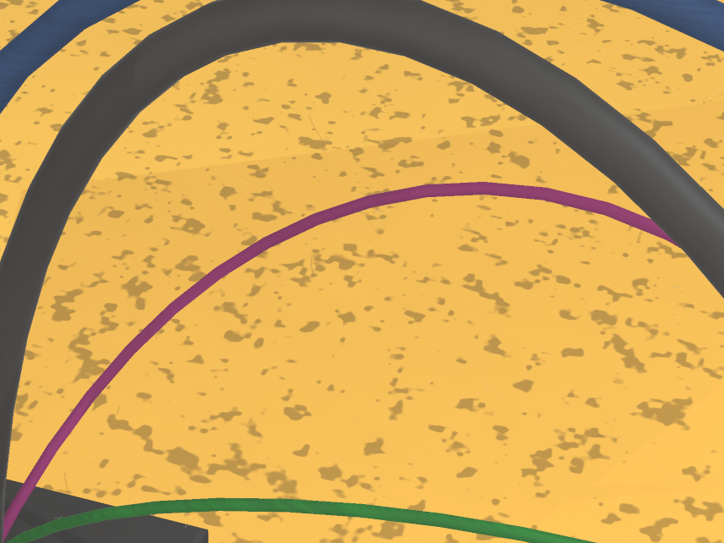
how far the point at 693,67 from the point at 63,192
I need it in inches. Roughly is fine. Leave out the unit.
23
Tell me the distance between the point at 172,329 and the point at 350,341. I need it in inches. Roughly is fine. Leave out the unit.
3
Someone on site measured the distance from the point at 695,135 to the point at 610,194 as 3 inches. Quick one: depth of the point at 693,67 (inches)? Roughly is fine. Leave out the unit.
44
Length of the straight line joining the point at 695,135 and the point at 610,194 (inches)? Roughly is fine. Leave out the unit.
3
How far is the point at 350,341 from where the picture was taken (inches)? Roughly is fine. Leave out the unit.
36
